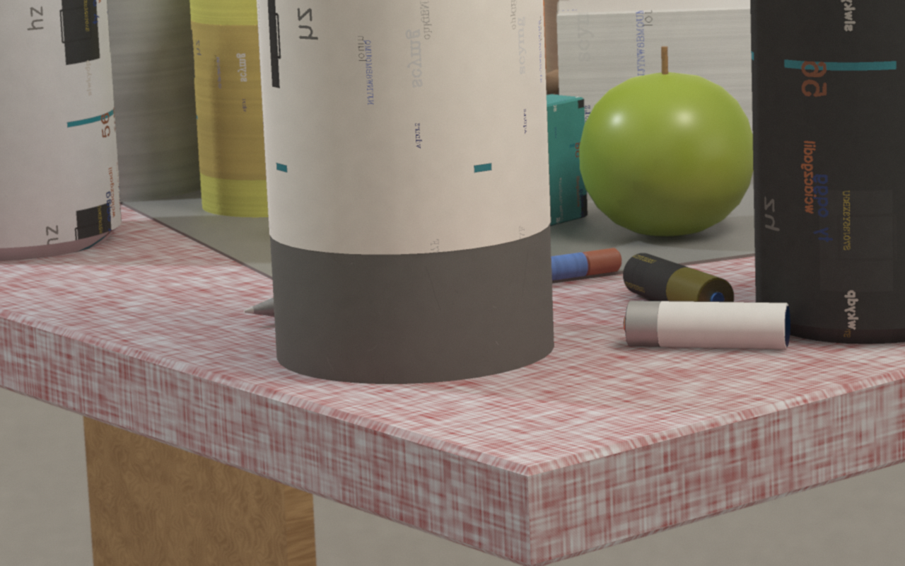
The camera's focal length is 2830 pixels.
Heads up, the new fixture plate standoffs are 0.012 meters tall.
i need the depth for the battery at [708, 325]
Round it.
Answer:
0.88 meters.
